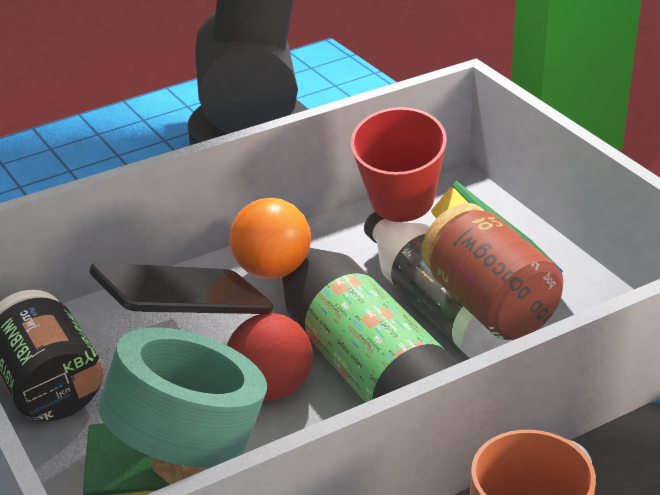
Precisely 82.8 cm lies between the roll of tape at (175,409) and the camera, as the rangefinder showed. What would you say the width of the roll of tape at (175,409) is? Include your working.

Depth ≈ 82.8 cm (your figure)
Edge pixels: (108, 373), (254, 422)
Size in pixels = √((254 − 108)² + (422 − 373)²) = 154 px
Focal length ≈ 1200 px
Actual size = depth × size in pixels / focal length = 82.8 × 154 / 1200 = 10.6 cm
